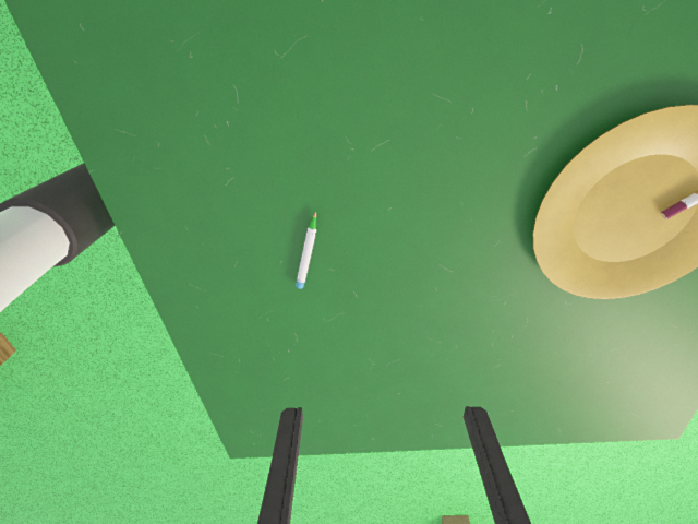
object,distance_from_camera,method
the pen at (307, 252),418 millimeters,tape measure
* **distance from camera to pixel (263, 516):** 92 millimeters
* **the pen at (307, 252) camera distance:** 418 millimeters
